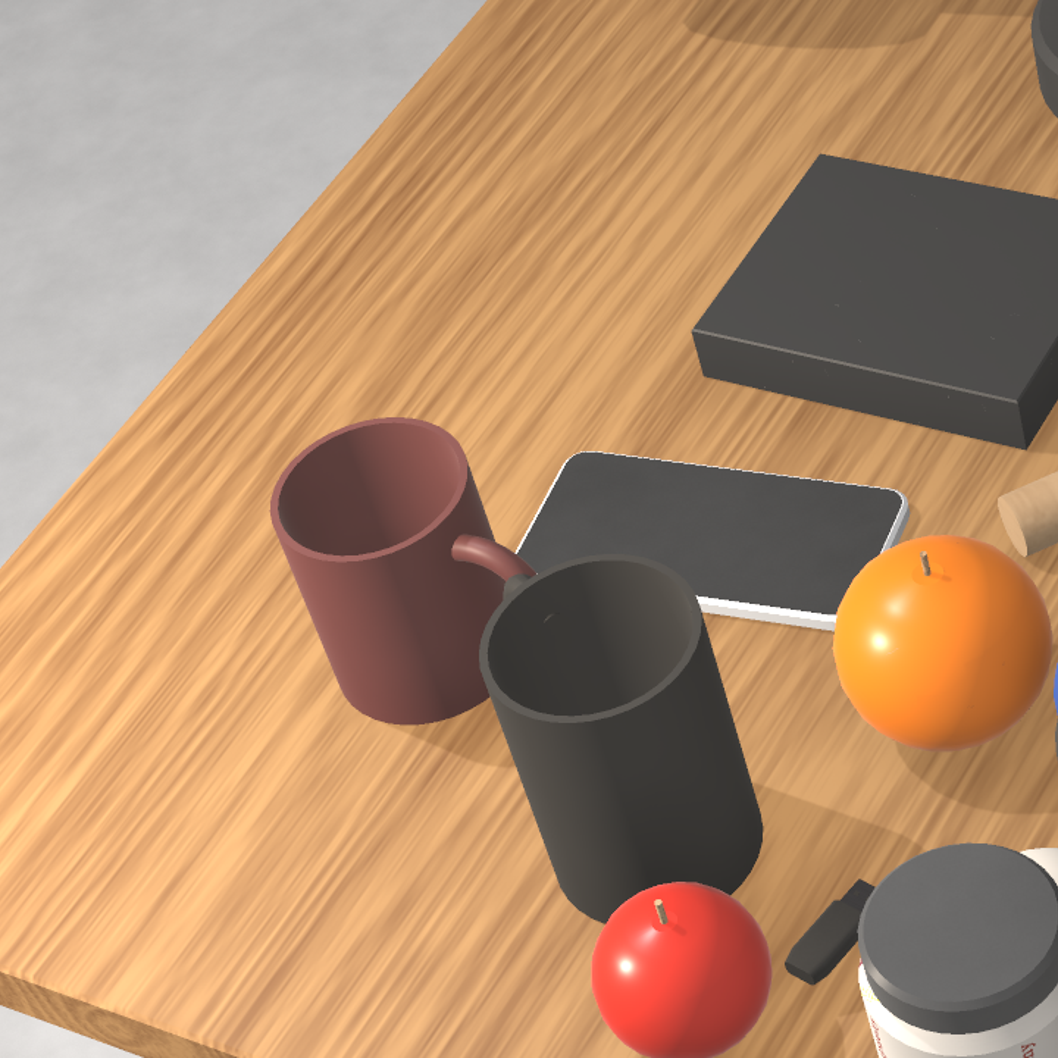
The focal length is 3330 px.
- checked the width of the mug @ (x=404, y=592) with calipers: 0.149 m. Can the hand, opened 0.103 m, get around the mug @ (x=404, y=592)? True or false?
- false
